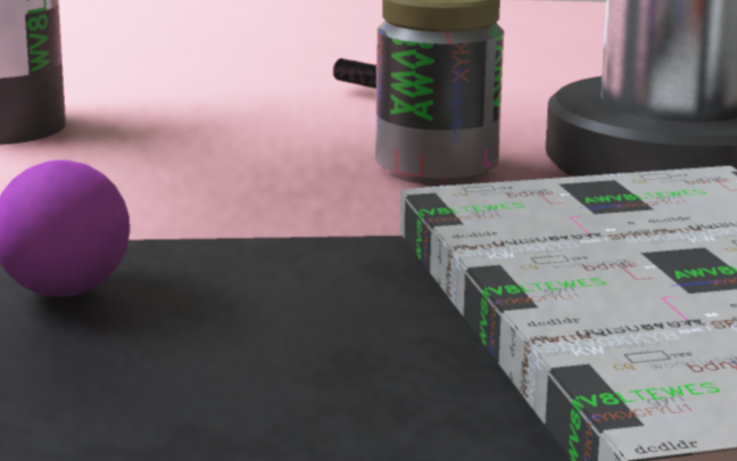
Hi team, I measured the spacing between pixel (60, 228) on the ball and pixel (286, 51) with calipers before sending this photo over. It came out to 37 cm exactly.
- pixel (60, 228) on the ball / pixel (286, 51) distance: 37 cm.
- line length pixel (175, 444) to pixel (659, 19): 28 cm.
